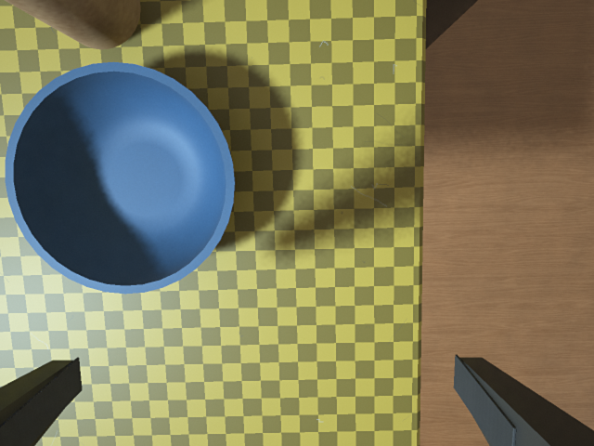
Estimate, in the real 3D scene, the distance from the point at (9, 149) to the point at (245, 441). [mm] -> 153
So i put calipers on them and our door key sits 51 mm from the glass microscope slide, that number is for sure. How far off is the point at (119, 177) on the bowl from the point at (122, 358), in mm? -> 80
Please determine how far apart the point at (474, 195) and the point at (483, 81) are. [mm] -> 211
